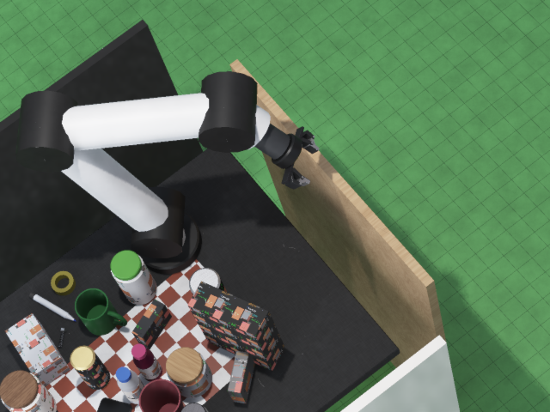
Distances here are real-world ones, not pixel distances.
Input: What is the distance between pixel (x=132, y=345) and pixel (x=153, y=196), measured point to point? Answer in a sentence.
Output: The vector from pixel (x=132, y=345) to pixel (x=153, y=196) has a length of 0.3 m.
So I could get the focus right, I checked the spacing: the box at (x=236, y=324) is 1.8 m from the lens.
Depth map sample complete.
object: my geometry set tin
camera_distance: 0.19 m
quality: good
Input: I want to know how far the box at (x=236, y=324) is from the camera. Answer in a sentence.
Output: The camera sees the box at (x=236, y=324) at a depth of 1.8 m.
